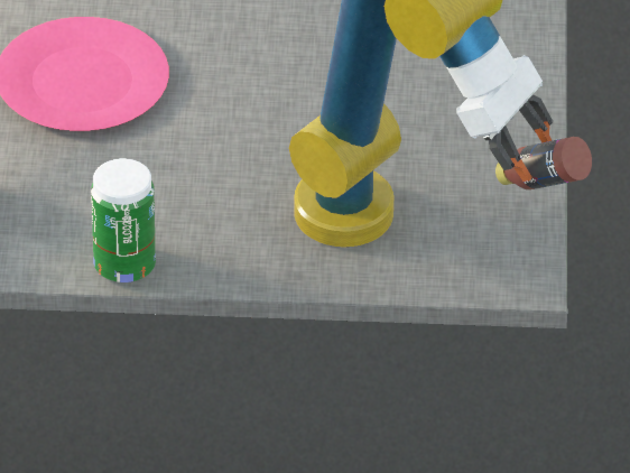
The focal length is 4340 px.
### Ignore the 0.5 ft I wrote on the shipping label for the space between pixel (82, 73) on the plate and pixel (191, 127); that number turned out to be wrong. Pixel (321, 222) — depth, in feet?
18.1 ft

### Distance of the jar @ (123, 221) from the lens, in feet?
17.7 ft

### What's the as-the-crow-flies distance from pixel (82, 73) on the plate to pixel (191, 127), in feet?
0.6 ft

